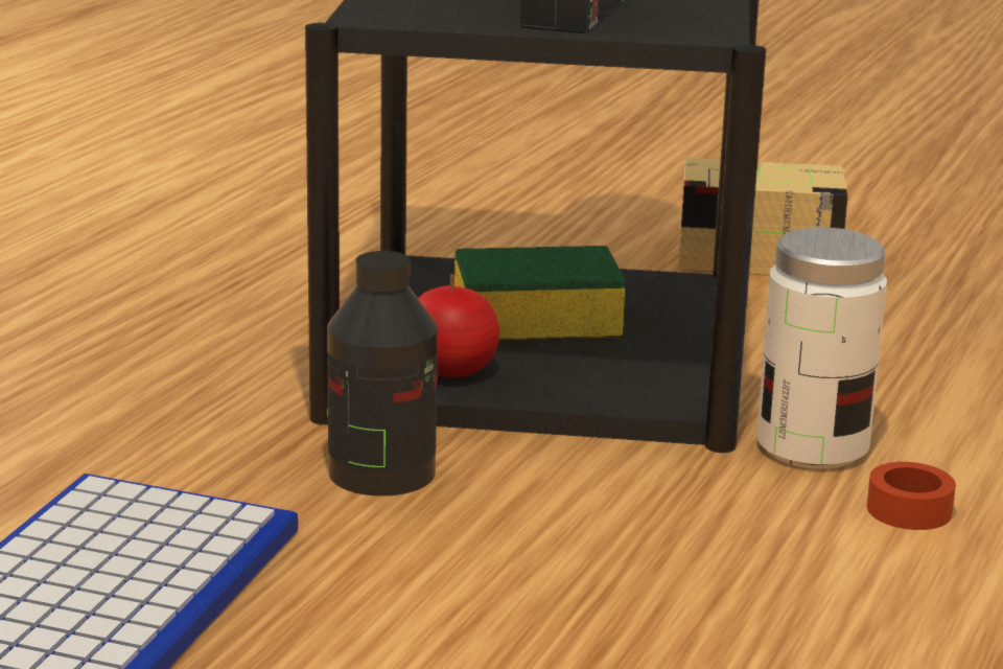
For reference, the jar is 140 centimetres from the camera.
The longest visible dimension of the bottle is 17 centimetres.
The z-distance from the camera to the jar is 140 centimetres.
